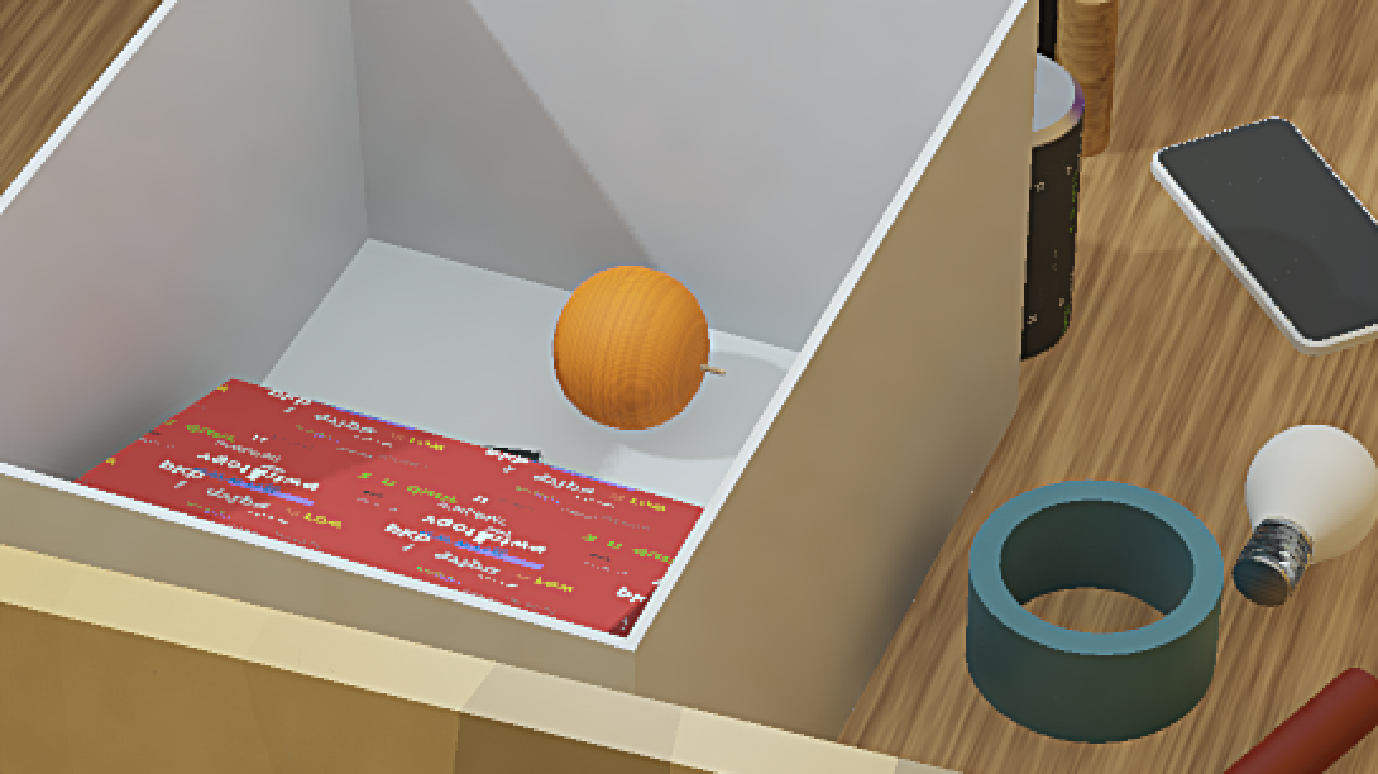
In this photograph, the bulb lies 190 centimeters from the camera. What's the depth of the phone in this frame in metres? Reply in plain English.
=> Depth: 2.08 m.
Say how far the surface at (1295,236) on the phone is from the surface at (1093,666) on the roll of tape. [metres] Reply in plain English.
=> I get 0.34 m.
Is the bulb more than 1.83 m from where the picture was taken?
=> yes
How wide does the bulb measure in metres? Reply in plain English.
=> 0.05 m
